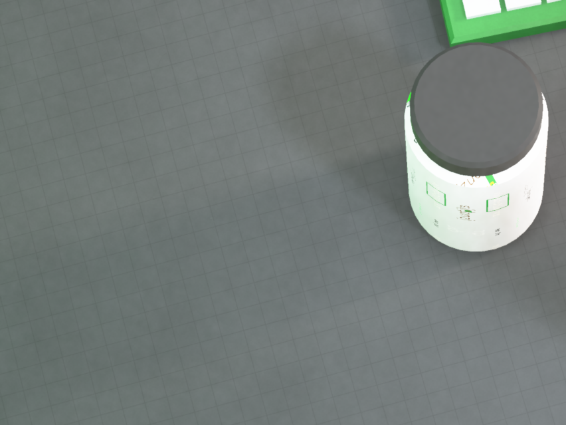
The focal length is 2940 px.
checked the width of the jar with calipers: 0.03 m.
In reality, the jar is 0.03 m wide.
